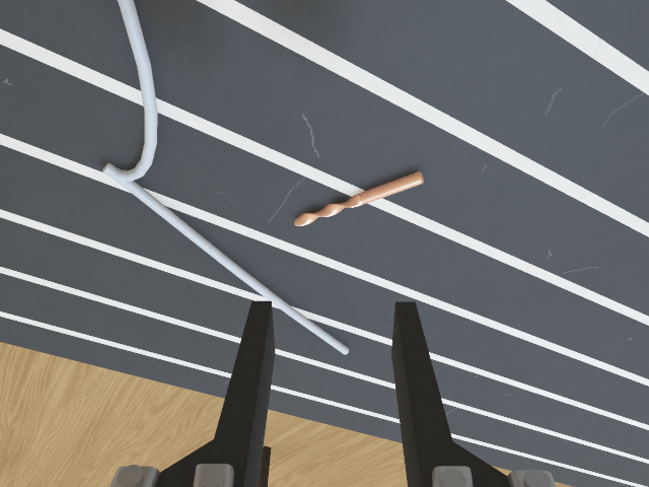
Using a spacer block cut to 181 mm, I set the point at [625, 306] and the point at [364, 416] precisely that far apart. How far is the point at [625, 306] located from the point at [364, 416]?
181 mm
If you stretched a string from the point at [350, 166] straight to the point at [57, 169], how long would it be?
Around 107 mm
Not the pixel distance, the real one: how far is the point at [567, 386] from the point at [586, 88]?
Around 213 mm
